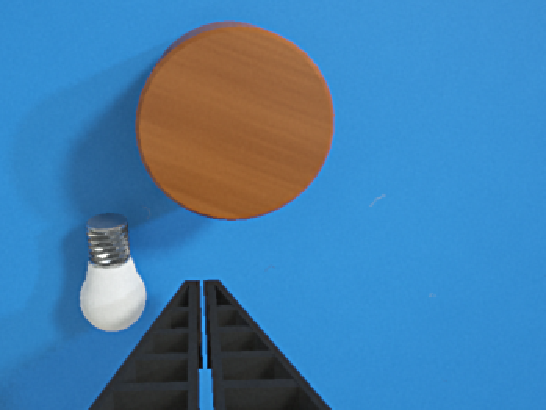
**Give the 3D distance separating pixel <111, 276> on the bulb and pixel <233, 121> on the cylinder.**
57 mm

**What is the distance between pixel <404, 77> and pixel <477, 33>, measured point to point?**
21 mm

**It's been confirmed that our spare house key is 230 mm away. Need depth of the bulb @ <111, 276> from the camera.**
134 mm

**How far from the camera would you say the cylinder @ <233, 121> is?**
110 mm

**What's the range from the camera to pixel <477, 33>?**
140 mm

